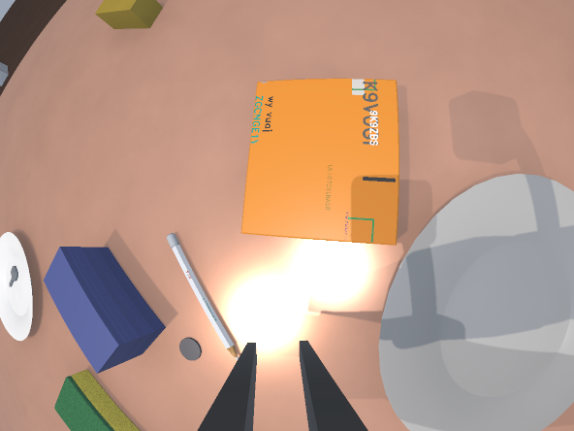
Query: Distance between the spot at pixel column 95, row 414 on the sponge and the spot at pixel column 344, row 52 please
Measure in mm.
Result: 372
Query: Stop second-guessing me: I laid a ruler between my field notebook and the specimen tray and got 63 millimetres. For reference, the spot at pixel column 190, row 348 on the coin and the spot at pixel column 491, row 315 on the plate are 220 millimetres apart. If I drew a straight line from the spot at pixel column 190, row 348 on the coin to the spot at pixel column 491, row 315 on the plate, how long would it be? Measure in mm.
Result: 220
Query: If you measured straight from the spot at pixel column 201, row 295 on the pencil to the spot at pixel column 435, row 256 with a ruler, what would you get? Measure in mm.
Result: 161
